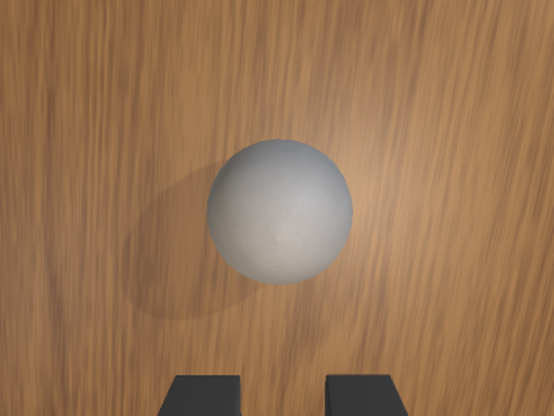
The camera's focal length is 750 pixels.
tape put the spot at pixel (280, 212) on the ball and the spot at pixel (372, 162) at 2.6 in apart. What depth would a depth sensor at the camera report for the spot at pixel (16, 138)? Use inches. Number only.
12

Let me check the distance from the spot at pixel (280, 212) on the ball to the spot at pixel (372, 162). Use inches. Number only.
2.6

